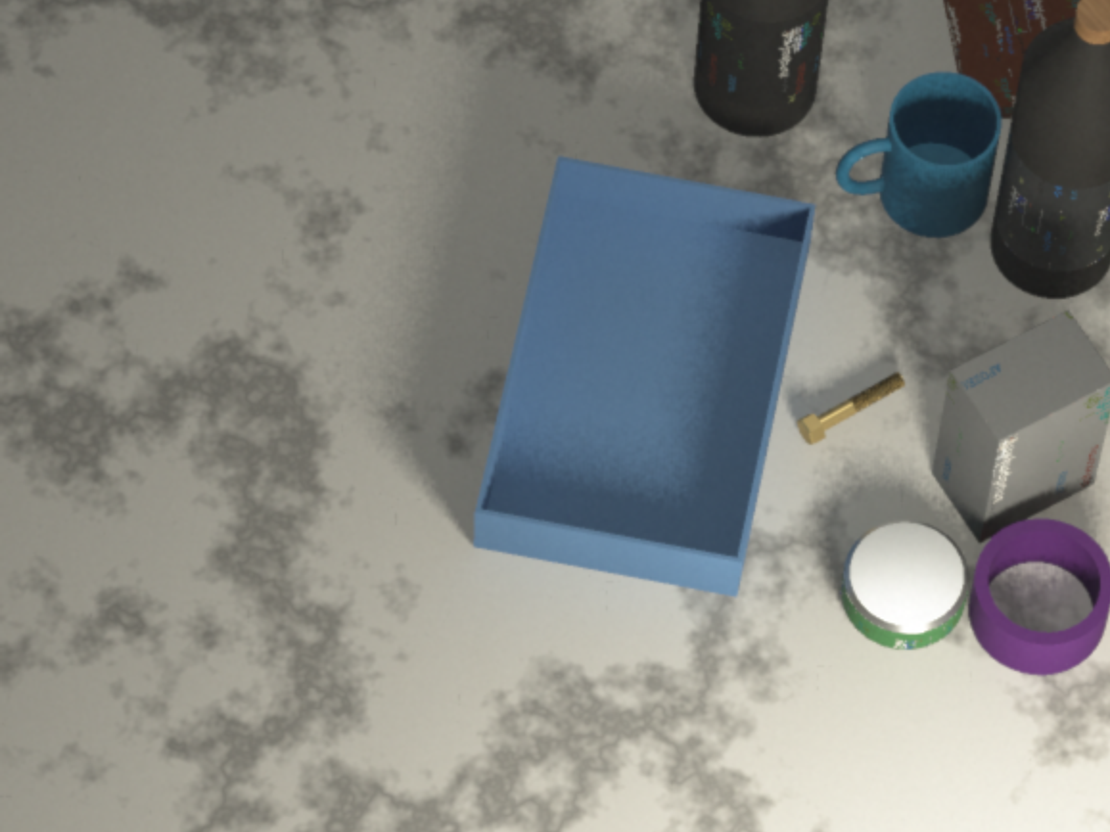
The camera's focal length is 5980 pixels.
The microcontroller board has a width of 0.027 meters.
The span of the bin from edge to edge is 0.18 meters.
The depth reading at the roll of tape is 4.07 meters.
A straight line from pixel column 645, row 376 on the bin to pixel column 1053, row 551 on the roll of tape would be 0.31 meters long.
